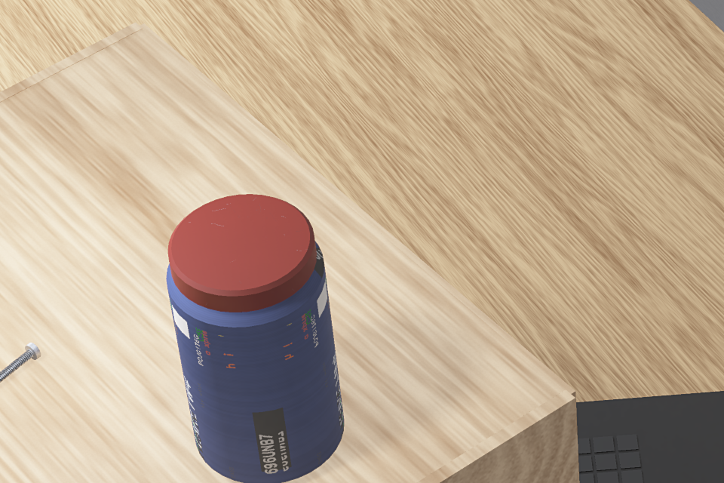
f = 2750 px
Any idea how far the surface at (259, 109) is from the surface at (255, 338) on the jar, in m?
About 1.2 m.

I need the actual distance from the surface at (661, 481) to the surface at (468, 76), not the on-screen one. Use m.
About 0.5 m.

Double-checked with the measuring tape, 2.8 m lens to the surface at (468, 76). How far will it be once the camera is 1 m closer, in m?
1.8 m.

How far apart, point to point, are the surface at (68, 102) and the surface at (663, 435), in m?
About 0.8 m.

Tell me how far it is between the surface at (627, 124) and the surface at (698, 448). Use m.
About 0.4 m.

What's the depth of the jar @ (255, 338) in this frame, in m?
About 1.5 m.

